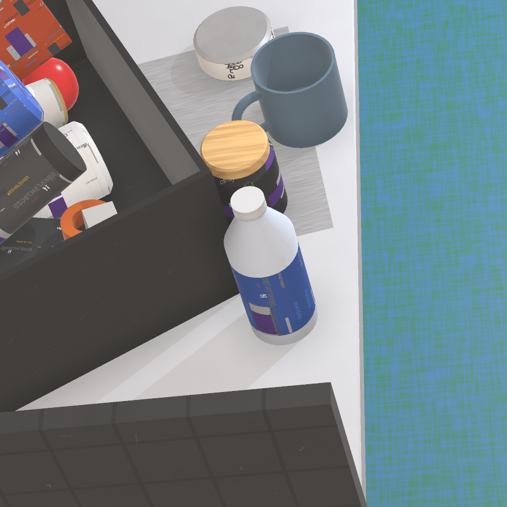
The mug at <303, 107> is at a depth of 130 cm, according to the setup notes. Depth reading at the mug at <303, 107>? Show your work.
Distance = 130.0 cm (given)
There's nothing to calculate: the depth is 130.0 cm.
